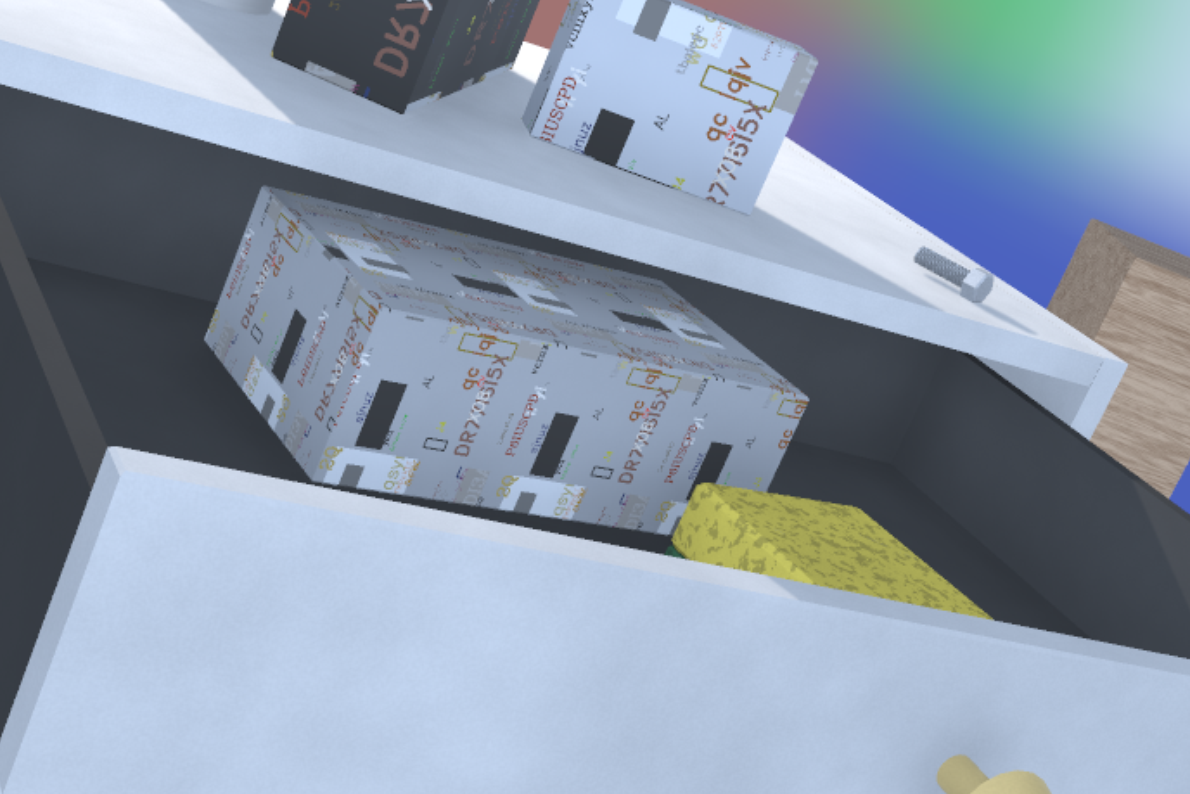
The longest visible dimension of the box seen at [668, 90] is 9.7 cm.
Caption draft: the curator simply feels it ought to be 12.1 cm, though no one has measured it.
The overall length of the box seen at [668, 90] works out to 9.7 cm.
